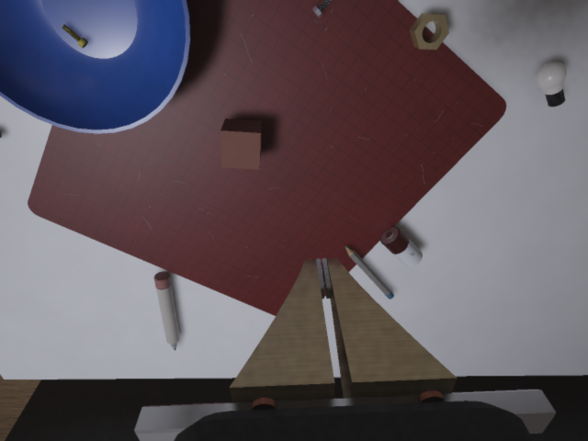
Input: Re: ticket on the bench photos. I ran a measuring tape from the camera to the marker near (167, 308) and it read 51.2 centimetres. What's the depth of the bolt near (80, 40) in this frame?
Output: ~32.2 centimetres
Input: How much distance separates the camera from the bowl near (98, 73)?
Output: ~34.4 centimetres
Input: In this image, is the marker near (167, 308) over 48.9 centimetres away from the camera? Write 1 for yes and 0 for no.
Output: 1
